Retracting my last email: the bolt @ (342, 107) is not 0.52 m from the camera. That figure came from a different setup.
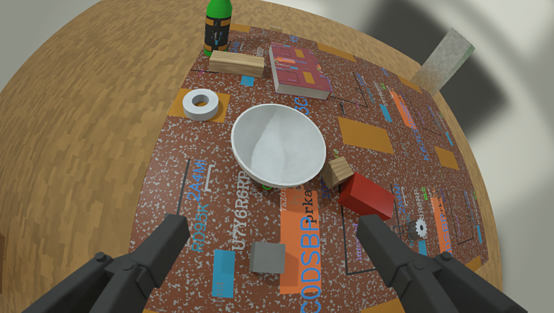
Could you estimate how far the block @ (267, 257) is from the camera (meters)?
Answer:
It's 0.214 m away.
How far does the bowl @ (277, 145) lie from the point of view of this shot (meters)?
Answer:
Estimated at 0.341 m.
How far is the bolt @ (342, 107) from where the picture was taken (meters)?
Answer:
Roughly 0.441 m.
